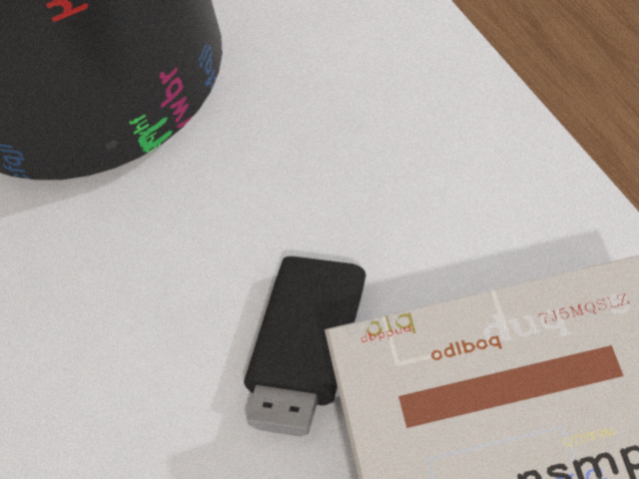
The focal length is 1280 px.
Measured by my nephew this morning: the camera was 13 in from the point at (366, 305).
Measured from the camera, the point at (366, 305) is 13 in away.
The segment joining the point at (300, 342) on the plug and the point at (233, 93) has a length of 3.8 in.
